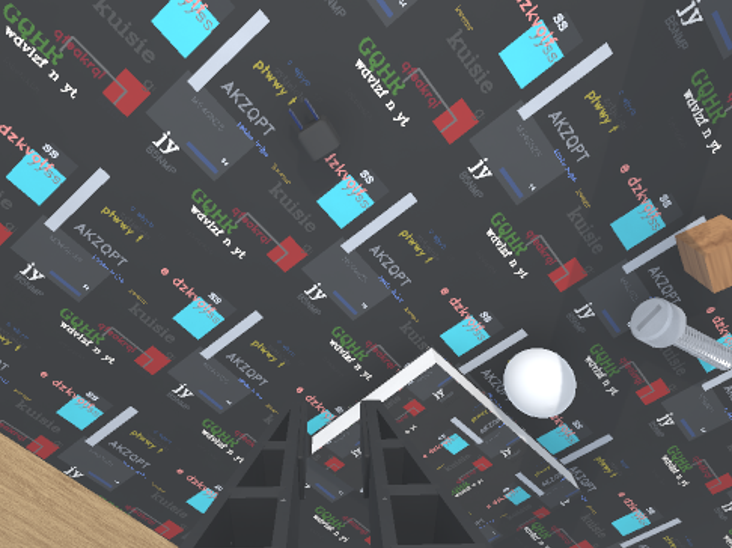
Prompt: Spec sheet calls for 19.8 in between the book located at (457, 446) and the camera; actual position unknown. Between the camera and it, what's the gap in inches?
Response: 18.8 in

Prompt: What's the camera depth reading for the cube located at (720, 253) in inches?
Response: 15 in

